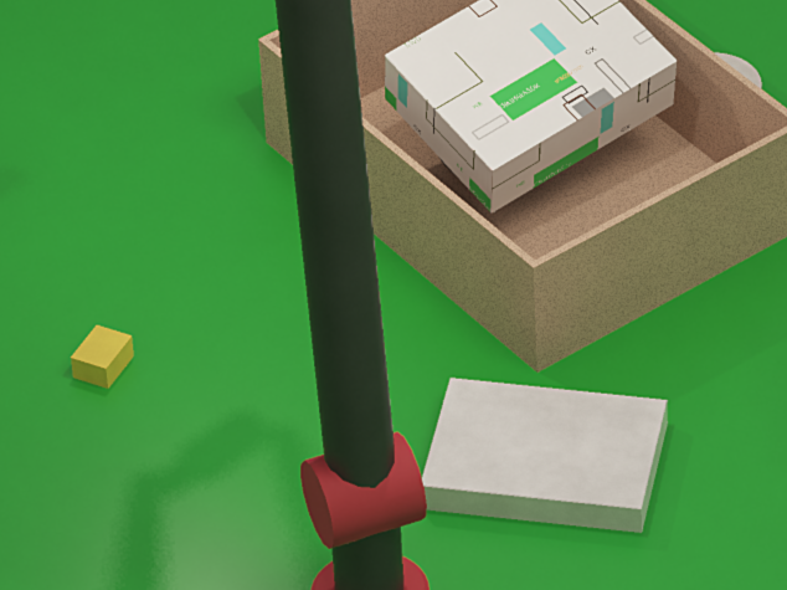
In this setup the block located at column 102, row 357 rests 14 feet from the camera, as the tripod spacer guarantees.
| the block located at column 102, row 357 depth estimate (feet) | 14 |
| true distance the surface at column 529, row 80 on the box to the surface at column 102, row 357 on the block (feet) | 1.3 |
